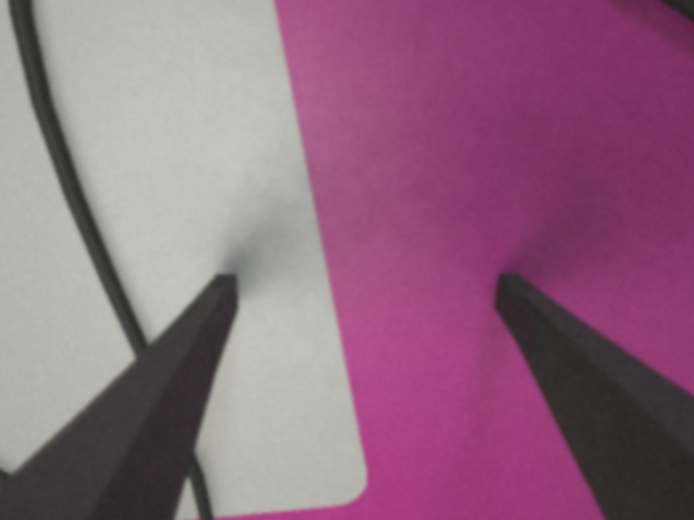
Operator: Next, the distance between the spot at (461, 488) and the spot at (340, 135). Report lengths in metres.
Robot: 0.125
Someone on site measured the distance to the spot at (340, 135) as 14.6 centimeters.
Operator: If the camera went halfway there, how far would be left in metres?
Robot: 0.073
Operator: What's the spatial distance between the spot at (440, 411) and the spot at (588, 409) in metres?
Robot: 0.081
